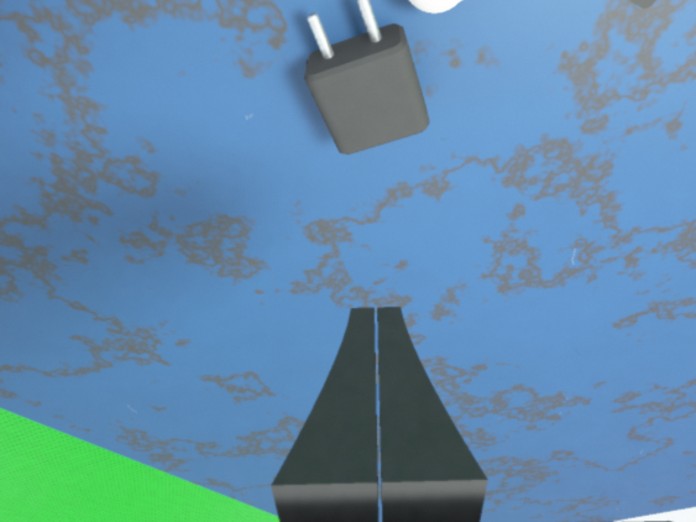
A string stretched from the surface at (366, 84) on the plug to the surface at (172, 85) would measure 3.3 in.
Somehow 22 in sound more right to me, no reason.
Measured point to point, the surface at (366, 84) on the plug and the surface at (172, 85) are 3.3 in apart.
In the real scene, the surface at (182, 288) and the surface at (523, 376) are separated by 10.7 in, point to point.
